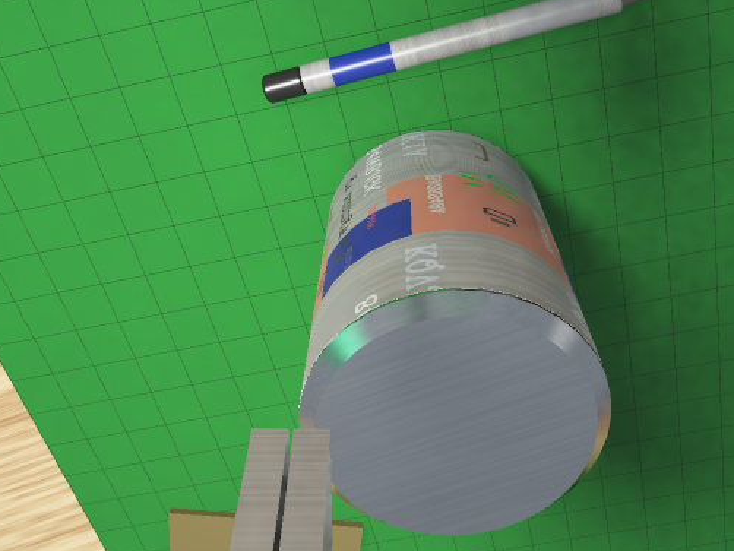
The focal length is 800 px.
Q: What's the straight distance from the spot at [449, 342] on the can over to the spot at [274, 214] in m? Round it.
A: About 0.12 metres
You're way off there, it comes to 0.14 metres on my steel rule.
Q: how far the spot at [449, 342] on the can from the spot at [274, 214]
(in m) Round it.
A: 0.14 metres
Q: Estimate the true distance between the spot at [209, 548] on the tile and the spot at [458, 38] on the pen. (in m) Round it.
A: About 0.28 metres
